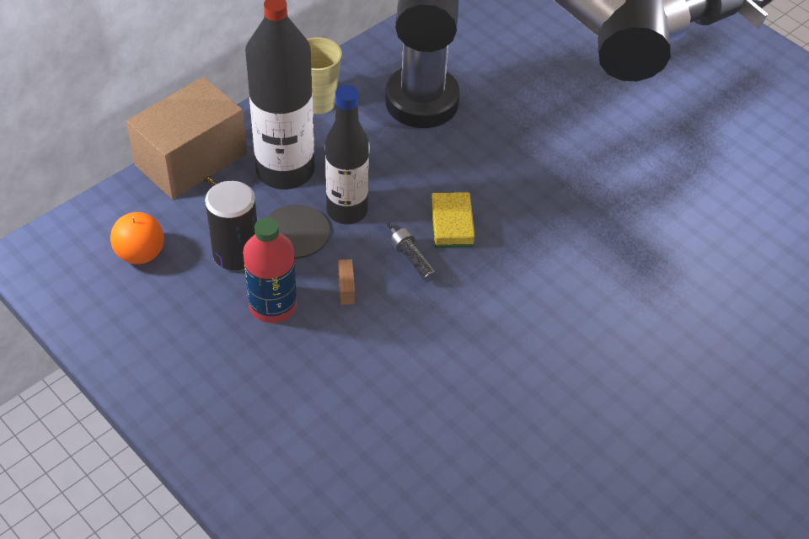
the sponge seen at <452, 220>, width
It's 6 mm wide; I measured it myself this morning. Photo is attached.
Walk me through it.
6 mm can't be right, so I'll go by the picture.
Distance from the camera ≈ 175.1 cm
Opposite edges: (432, 221), (471, 218)
Apparent size = sqrt((471 - 432)^2 + (221 - 218)^2) = 39 px
Focal length ≈ 1220 px
Real size = distance from the camera * apparent size / focal length = 175.1 * 39 / 1220 = 5.6 cm
